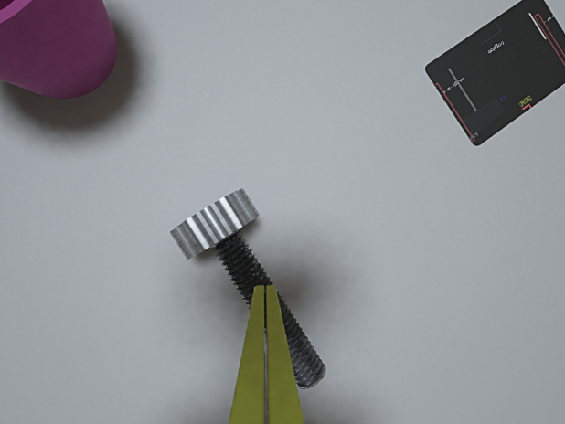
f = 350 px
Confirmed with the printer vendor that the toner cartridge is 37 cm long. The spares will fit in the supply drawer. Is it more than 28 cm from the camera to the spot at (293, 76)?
No.
